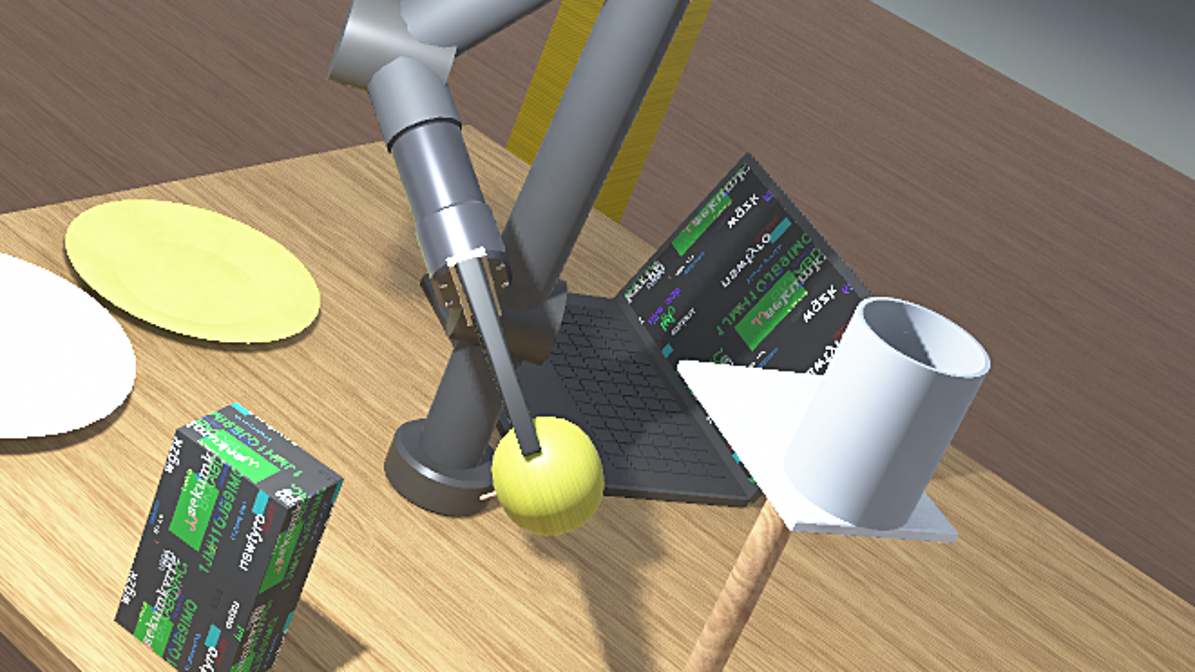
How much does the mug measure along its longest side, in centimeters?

12.9 cm

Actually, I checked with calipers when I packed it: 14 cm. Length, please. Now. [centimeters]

14 cm

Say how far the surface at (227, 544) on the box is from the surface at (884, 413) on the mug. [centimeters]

45.7 cm

